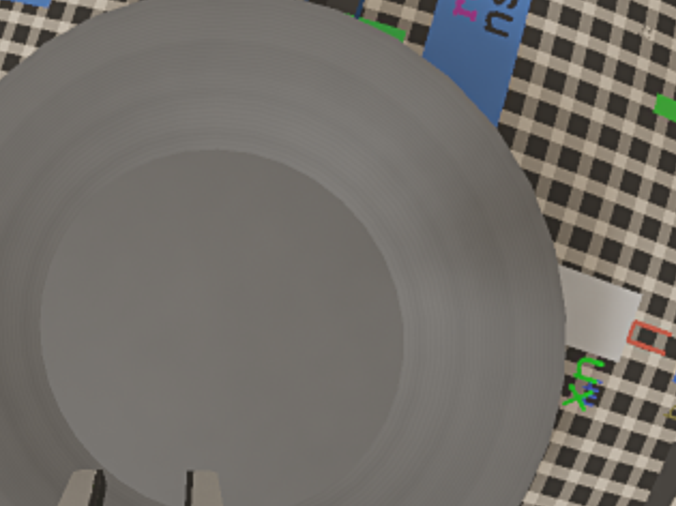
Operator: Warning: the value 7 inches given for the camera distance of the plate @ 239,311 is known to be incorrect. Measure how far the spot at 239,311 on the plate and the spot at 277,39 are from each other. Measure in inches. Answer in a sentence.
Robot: A straight line from the spot at 239,311 on the plate to the spot at 277,39 would be 3.3 inches long.
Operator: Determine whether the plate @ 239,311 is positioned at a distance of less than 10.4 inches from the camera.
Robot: yes
